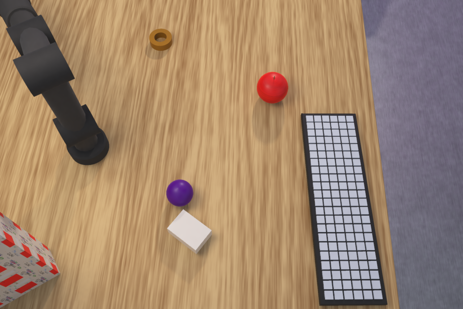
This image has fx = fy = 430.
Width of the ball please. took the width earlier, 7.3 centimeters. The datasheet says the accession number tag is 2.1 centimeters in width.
7.3 centimeters.

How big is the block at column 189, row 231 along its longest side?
Around 10.4 centimeters.

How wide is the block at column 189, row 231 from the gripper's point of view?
Around 7.2 centimeters.

